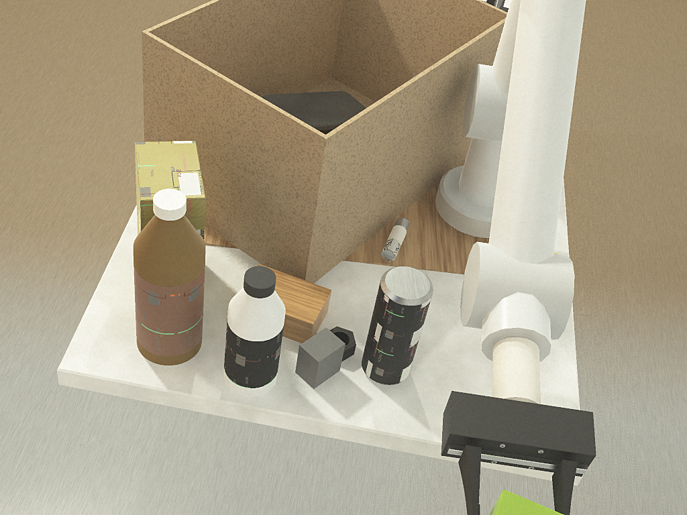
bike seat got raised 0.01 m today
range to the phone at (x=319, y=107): 1.17 m.
